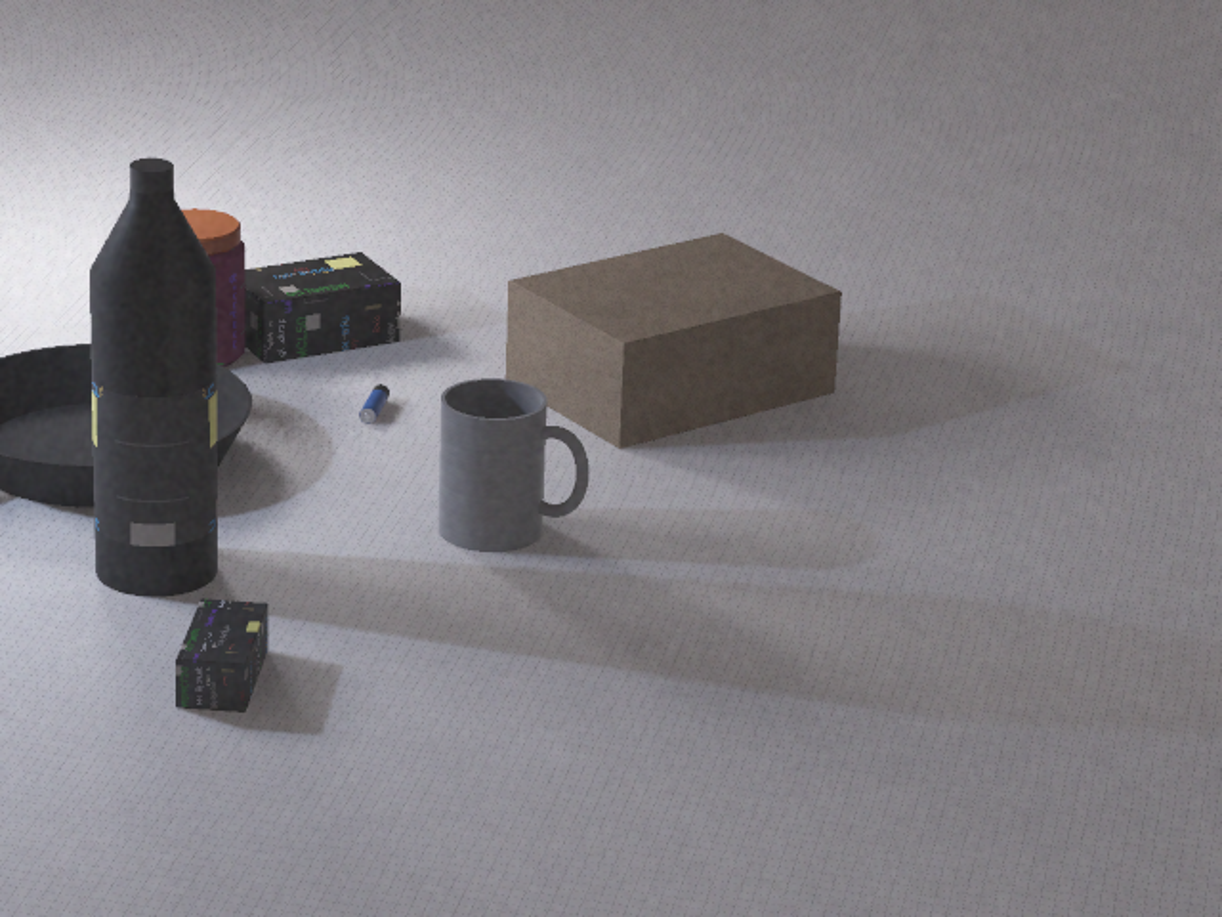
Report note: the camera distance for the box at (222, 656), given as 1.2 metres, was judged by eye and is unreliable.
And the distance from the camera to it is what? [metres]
Approx. 2.37 meters.
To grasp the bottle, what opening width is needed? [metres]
Approx. 0.09 meters.
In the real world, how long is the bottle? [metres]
Approx. 0.32 meters.
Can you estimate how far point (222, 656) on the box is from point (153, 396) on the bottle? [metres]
Approx. 0.21 meters.
